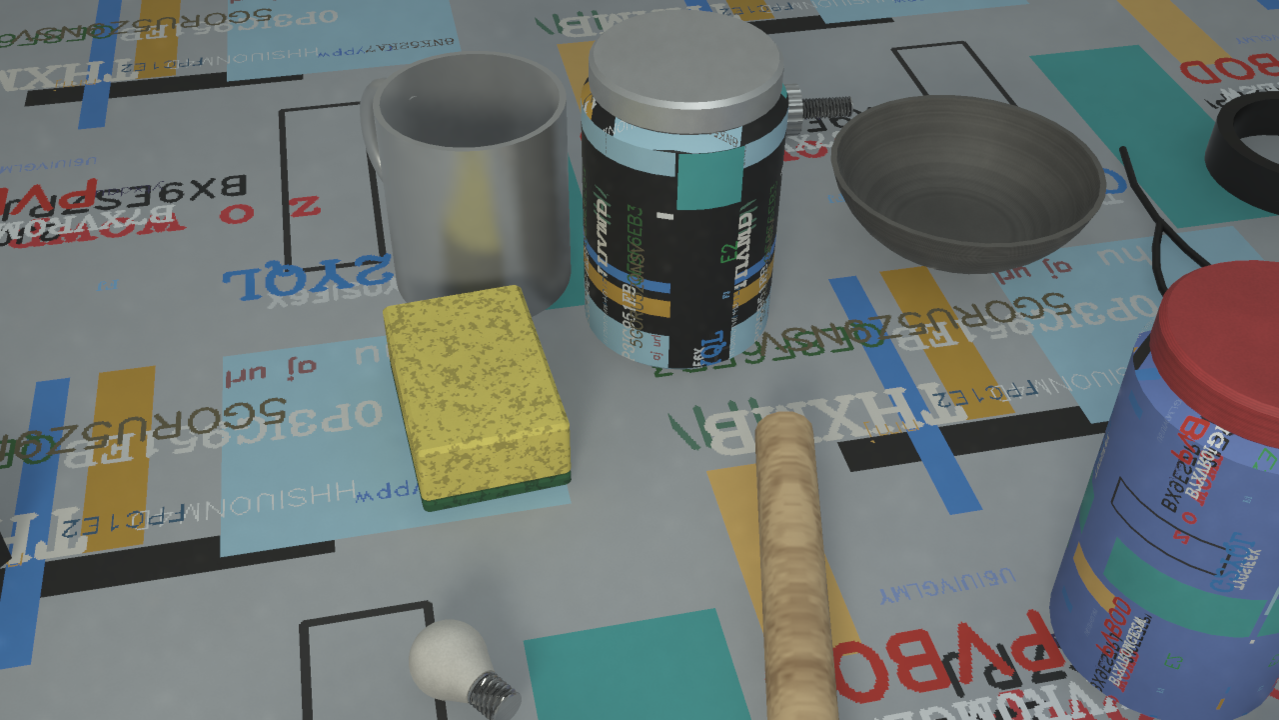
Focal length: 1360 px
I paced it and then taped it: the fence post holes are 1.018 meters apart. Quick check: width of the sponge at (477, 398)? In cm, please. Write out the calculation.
Distance from the camera ≈ 56.1 cm
Edges: (401, 411), (552, 379)
Apparent size = √((552 - 401)² + (411 - 379)²) = 154 px
Actual size = distance from the camera · apparent size / focal length = 56.1 · 154 / 1360 = 6.4 cm
